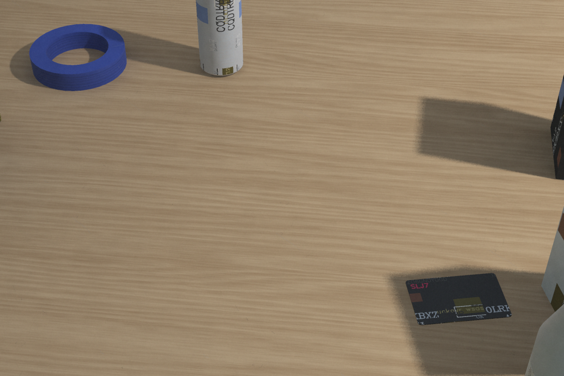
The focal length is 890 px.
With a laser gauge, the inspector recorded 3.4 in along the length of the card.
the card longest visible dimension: 3.4 in
